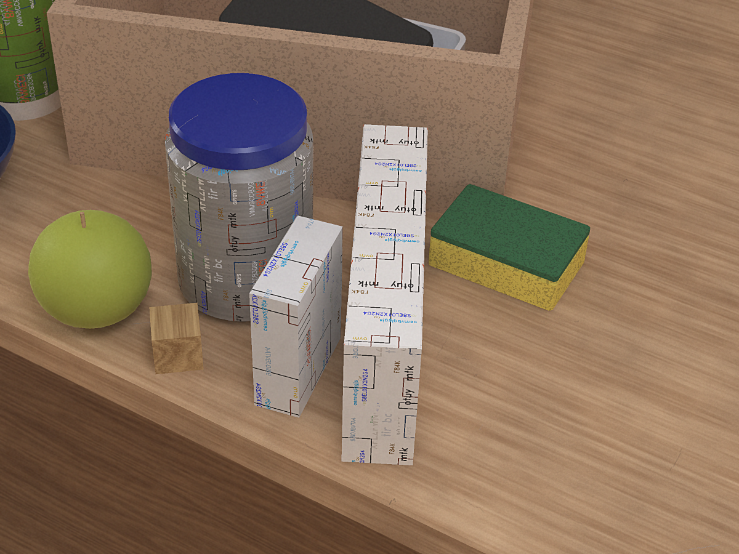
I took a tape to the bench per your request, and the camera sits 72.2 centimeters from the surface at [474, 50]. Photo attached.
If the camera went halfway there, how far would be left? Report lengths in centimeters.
It works out to 36.1 centimetres.

